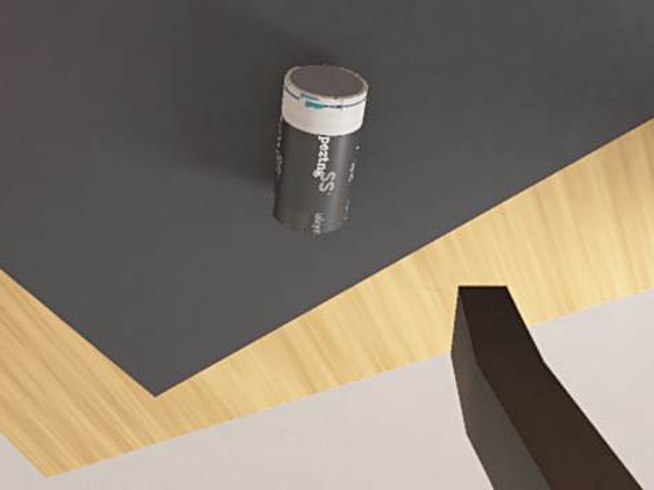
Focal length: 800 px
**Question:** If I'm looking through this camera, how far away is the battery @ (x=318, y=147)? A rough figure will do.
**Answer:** The battery @ (x=318, y=147) sits about 0.25 meters away.

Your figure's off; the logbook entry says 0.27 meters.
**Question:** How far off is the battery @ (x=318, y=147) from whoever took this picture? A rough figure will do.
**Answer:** It's 0.27 meters away.

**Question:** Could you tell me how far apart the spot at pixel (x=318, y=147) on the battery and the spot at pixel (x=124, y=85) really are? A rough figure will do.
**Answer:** Straight line: 0.08 meters.

